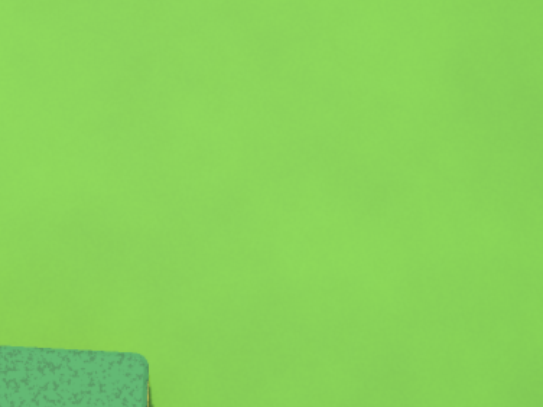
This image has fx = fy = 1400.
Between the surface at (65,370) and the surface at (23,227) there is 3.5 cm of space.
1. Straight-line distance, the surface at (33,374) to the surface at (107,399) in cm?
around 1.1 cm
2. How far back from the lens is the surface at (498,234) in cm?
around 23.3 cm
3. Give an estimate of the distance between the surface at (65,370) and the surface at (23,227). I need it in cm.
3.5 cm
